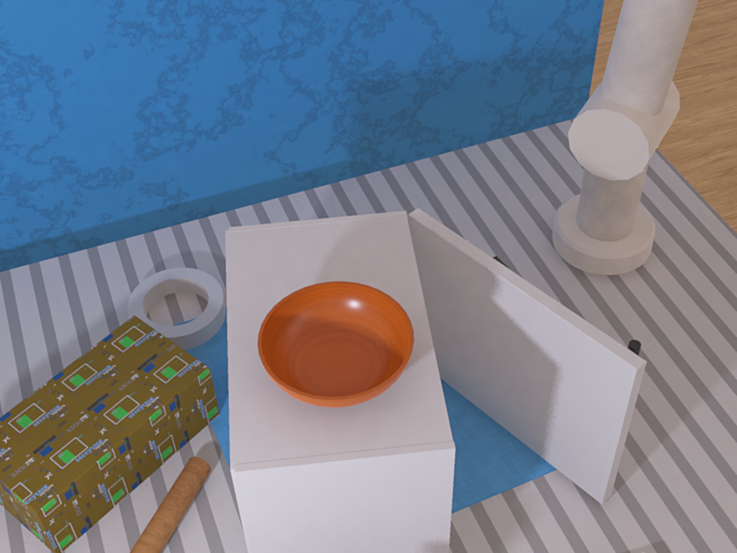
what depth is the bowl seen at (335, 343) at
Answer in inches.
About 34.5 inches.
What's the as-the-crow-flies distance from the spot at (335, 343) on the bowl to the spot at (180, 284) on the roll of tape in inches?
15.4 inches
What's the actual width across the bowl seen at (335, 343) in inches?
Close to 5 inches.
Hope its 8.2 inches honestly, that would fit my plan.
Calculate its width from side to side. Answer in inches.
About 5 inches.
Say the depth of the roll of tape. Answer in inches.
About 47.7 inches.
